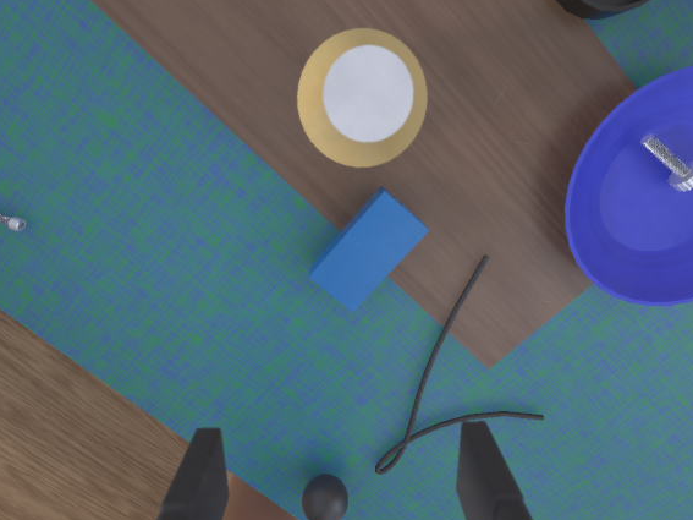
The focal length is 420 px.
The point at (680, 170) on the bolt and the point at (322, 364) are 28.2cm apart.
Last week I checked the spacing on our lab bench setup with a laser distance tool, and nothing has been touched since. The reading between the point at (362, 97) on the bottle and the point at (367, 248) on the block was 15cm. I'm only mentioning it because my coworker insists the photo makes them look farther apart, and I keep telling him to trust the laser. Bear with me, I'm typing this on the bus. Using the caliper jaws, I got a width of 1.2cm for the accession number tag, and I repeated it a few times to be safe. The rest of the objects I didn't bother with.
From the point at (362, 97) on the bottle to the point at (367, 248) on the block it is 15cm.
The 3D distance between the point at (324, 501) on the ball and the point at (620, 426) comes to 25.9cm.
